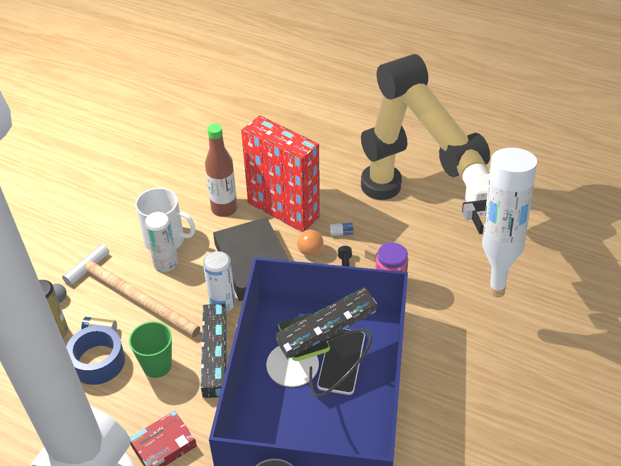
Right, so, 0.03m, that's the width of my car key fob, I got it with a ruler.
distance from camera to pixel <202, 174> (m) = 2
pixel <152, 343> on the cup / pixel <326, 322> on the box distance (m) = 0.3
